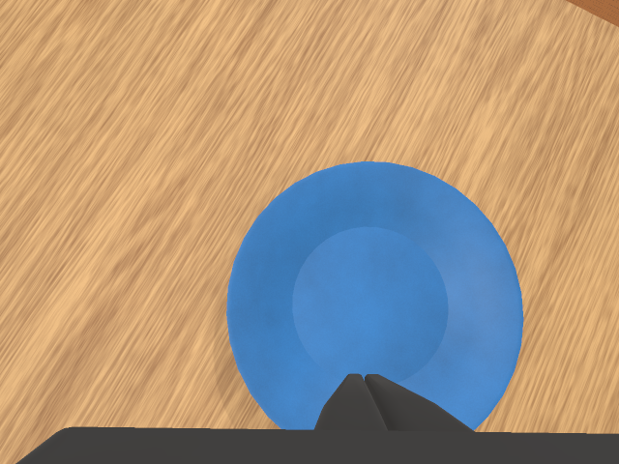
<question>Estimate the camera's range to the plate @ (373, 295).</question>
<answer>I'd estimate 0.269 m.</answer>
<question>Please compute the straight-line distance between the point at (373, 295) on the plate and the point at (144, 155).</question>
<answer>Close to 0.184 m.</answer>
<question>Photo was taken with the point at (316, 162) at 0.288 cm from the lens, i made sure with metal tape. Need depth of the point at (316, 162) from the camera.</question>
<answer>About 0.288 m, going by the photo. Is 0.288 cm a typo?</answer>
